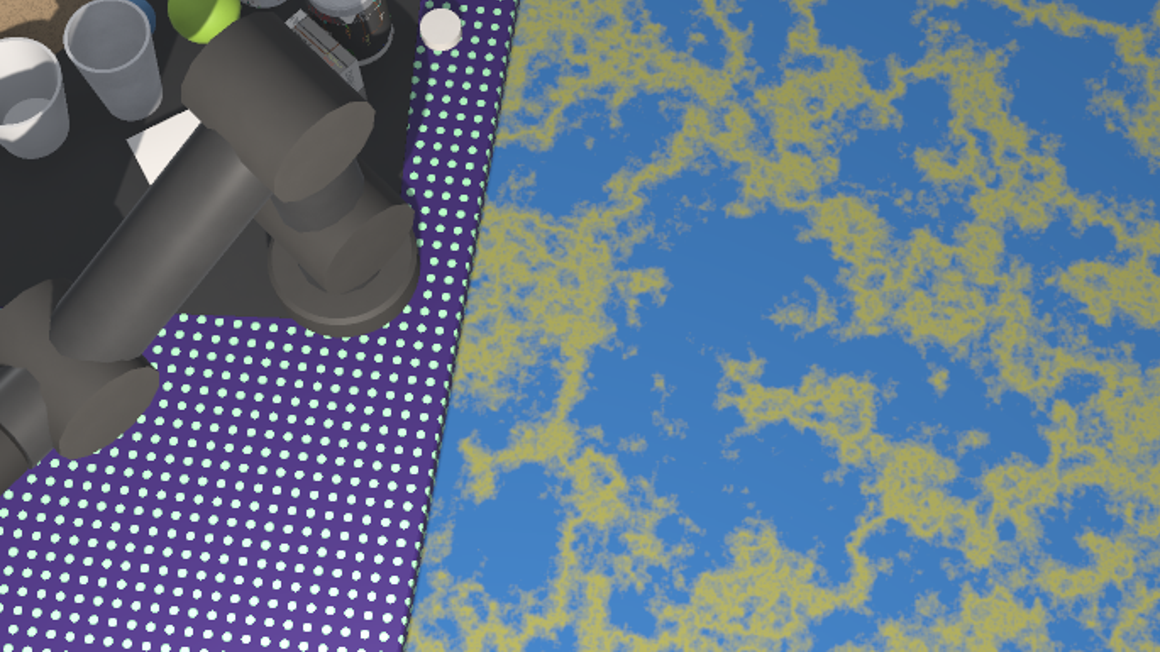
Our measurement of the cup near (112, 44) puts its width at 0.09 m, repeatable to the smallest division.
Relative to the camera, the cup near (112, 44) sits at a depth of 1.69 m.
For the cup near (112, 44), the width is 0.09 m.
